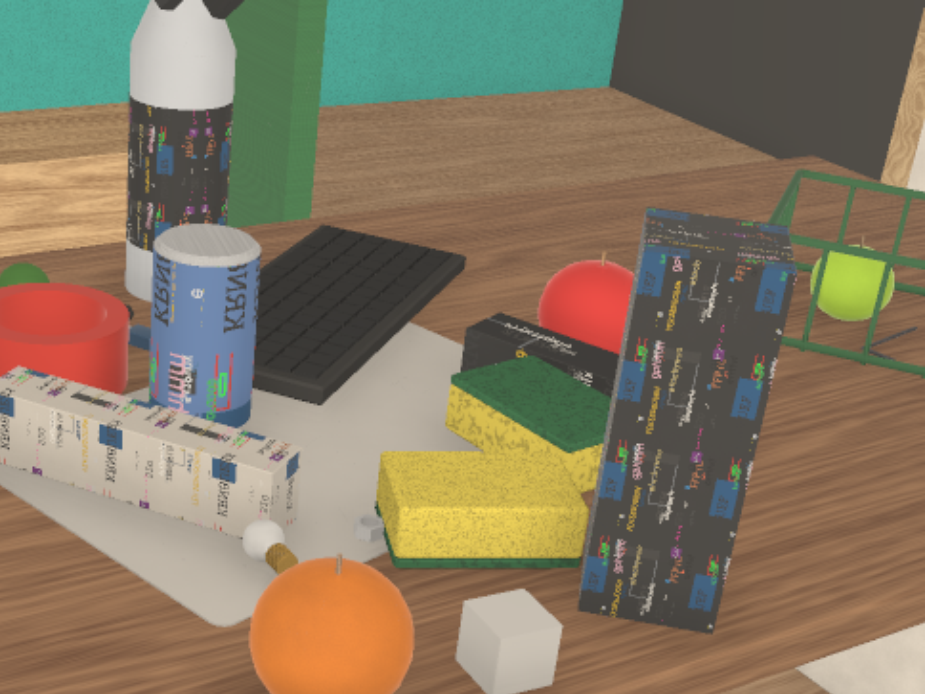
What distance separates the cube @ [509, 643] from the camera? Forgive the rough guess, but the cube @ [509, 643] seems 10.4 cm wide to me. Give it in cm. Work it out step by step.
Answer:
True size ≈ 5.6 cm
Endpoints: (456, 654), (561, 632)
Size in the image = √((561 − 456)² + (654 − 632)²) = 107 px
Focal length ≈ 1570 px
Depth = focal length × true size ÷ size in the image = 1570 × 5.6 ÷ 107 = 82.2 cm
